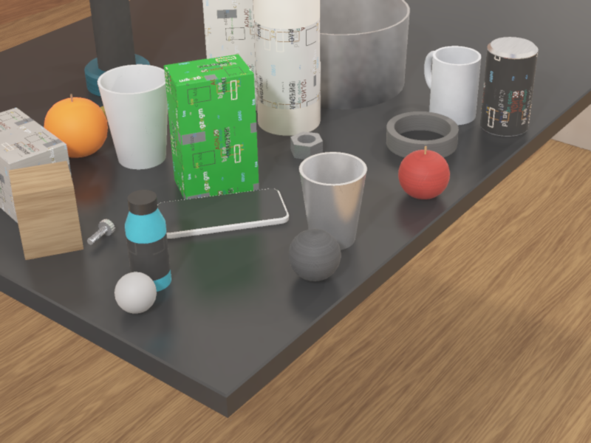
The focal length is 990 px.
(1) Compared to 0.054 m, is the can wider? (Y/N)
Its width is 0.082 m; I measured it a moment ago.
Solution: Y
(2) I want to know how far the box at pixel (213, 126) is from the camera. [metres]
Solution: 1.507
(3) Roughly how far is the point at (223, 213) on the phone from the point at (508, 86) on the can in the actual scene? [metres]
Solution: 0.541
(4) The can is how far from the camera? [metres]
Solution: 1.674
